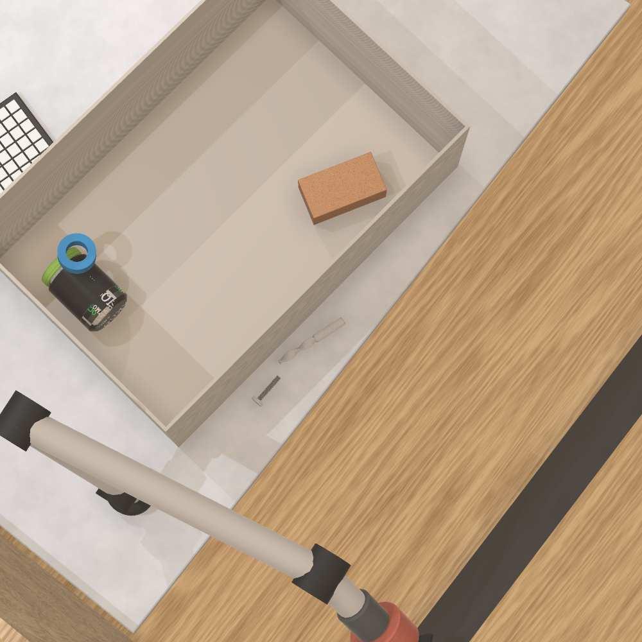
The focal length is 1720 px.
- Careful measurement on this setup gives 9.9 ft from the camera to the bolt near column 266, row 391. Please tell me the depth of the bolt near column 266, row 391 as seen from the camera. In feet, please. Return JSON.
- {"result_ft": 9.9}
